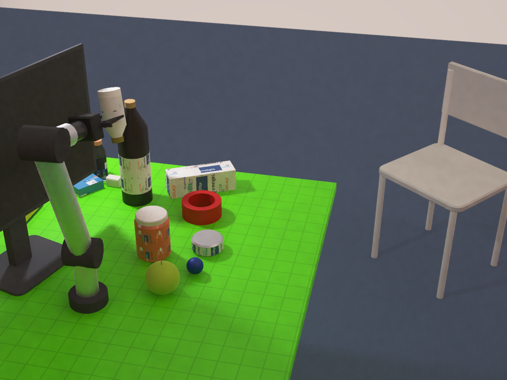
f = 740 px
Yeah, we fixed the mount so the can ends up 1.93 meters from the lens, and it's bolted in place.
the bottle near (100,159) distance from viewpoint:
2.26 meters
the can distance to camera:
1.93 meters
